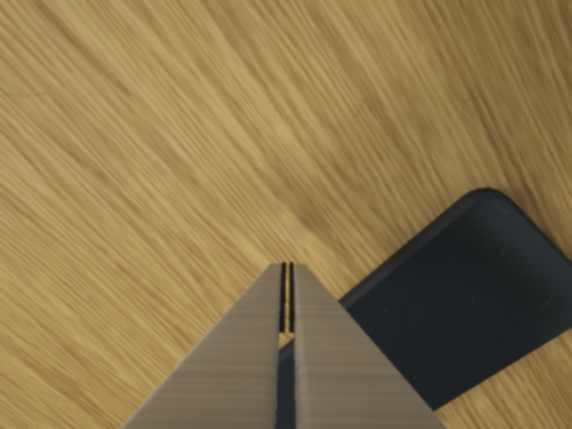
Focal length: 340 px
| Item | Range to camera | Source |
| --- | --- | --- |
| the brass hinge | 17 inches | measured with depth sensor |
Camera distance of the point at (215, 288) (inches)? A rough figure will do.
approx. 6 inches

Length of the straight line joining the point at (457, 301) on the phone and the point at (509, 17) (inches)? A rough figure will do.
approx. 4 inches

